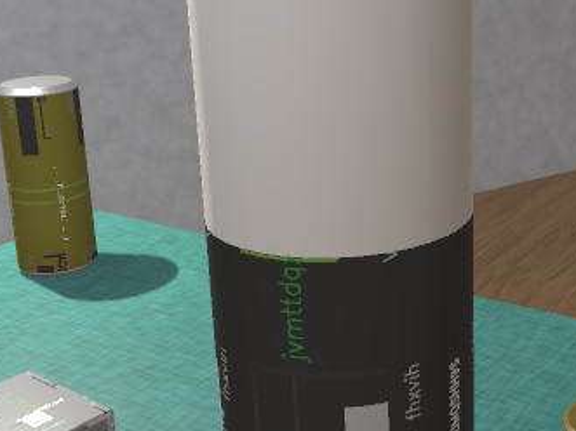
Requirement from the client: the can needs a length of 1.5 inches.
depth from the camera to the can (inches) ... 25.5
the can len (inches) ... 5.4
